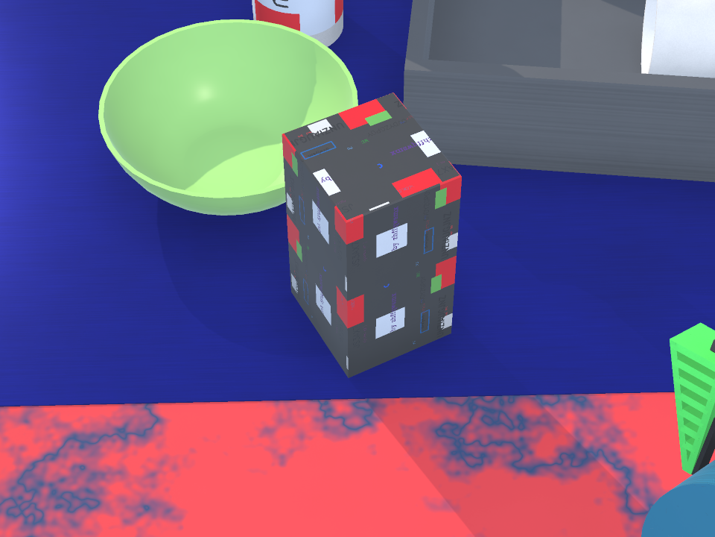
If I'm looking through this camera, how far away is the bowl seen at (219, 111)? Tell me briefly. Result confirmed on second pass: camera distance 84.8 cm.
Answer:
You said it's 84.8 cm.
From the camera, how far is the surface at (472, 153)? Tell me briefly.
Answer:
Depth: 82.1 cm.
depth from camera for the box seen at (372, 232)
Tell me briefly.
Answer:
It's 66.2 cm away.
